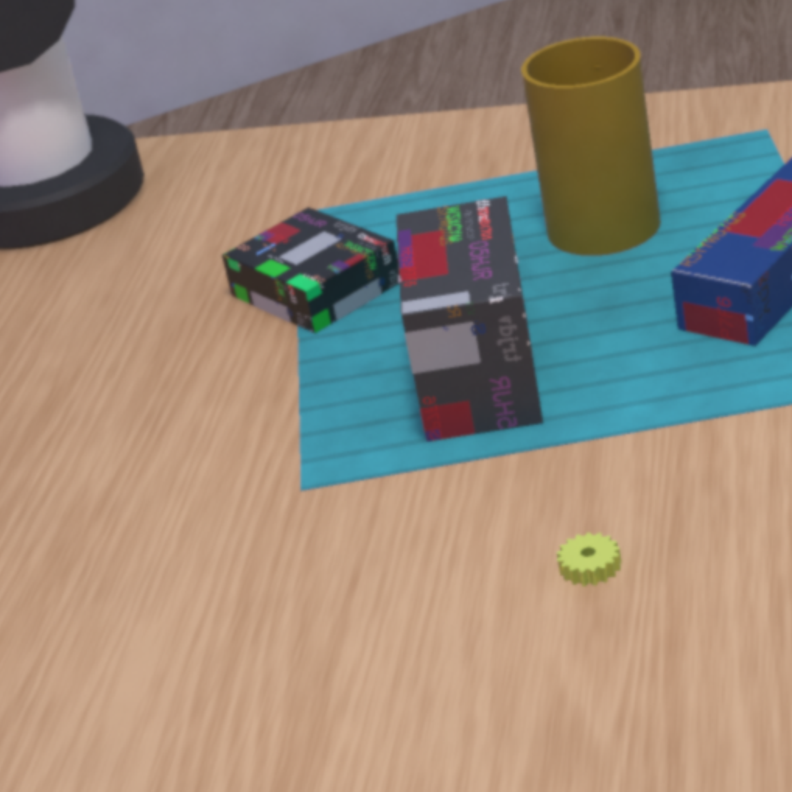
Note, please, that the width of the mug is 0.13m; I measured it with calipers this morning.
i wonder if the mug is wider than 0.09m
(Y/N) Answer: Y.
